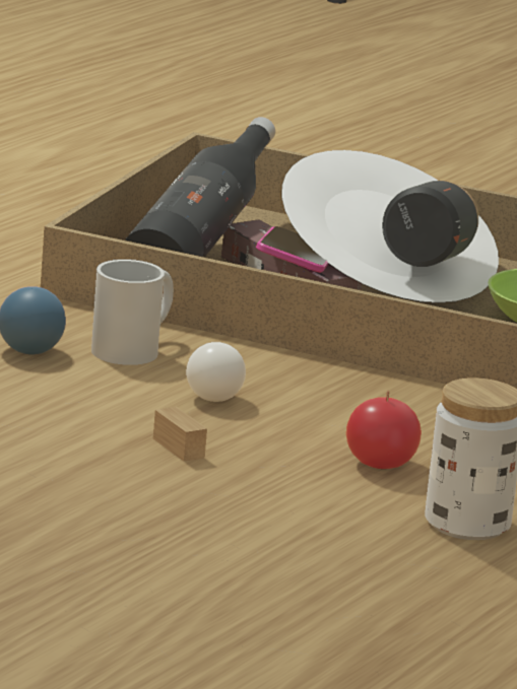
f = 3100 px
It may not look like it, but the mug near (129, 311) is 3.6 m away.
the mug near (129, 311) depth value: 3.6 m
